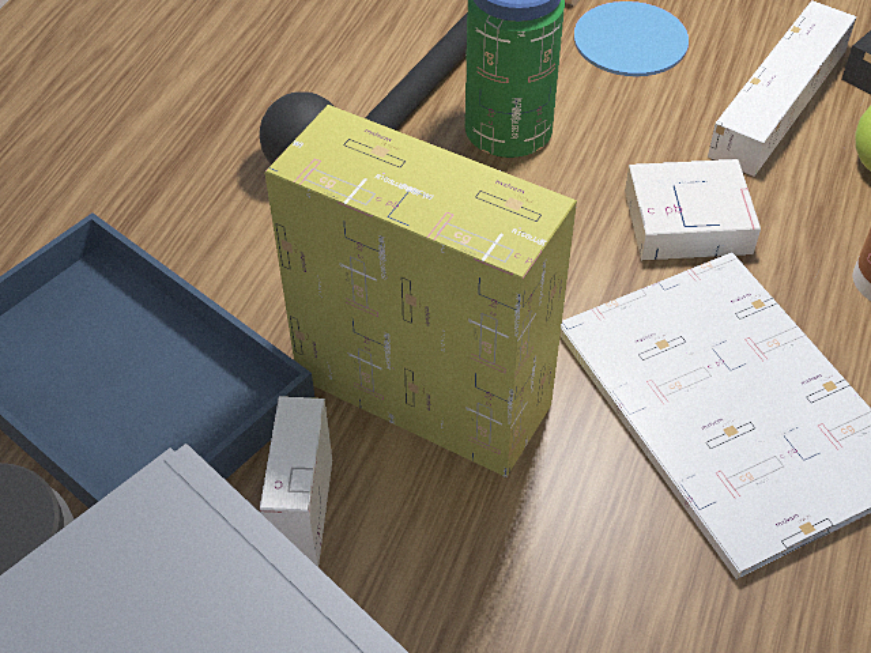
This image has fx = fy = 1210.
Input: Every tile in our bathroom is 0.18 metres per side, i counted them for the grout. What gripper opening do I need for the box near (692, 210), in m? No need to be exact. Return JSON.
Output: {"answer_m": 0.09}
